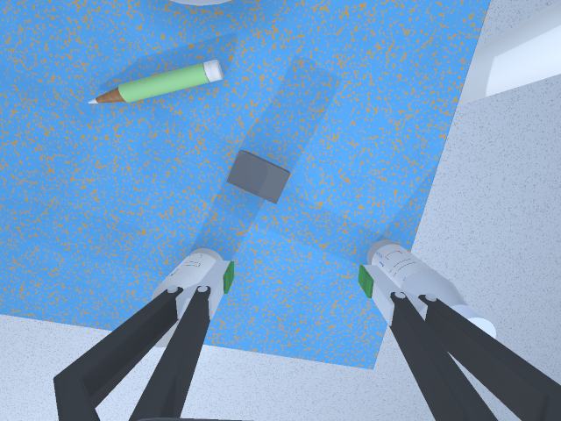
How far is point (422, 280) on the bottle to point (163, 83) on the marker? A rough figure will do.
29 cm

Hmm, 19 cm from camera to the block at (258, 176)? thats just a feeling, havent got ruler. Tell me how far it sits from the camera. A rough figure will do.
20 cm

